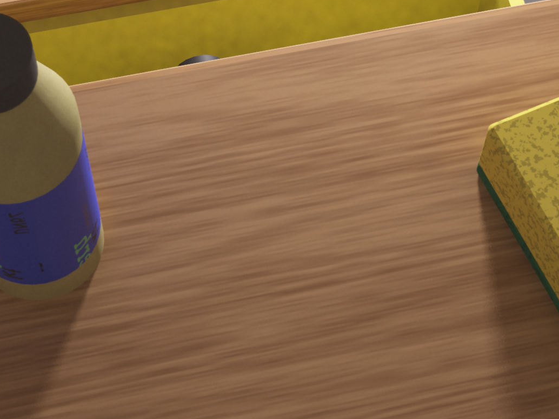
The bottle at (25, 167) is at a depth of 0.474 metres.
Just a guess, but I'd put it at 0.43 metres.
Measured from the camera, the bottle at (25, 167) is 0.474 metres away.
